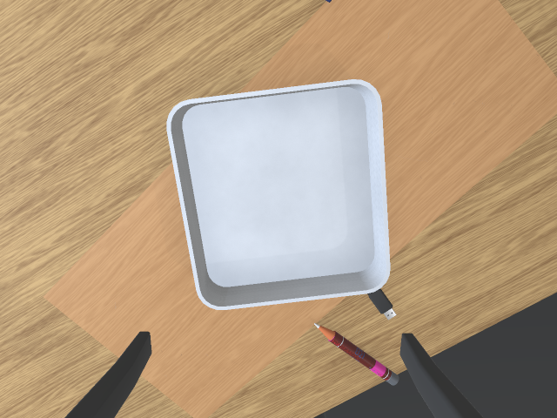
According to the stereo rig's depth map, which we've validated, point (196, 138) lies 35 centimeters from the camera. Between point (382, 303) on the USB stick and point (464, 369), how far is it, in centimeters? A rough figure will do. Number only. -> 33
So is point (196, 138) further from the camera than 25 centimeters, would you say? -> yes
